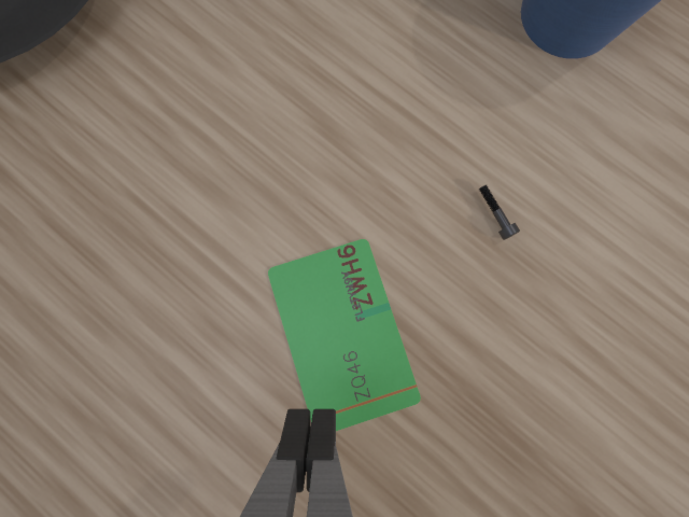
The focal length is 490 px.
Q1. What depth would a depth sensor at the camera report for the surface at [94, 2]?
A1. 280 mm.

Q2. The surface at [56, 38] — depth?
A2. 276 mm.

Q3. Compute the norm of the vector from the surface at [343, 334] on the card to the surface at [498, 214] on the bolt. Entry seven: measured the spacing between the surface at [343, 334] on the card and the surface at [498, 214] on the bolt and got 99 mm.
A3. 99 mm.

